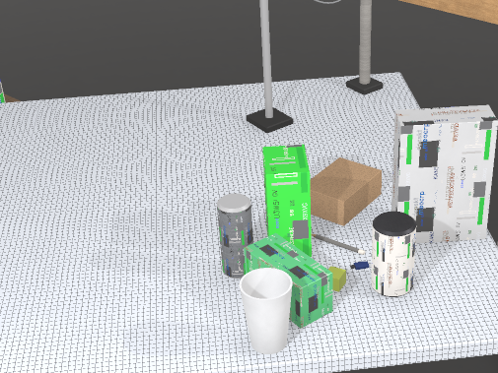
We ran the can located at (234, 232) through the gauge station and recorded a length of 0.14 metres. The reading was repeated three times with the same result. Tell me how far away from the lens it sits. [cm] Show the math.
Physical size = 14.0 cm (given)
Edges: (233, 193), (238, 277)
Size in the image = sqrt((238 - 233)^2 + (277 - 193)^2) = 84 px
Focal length: about 900 px
Distance from the camera = focal length * physical size / size in the image = 900 * 14.0 / 84 = 150.0 cm
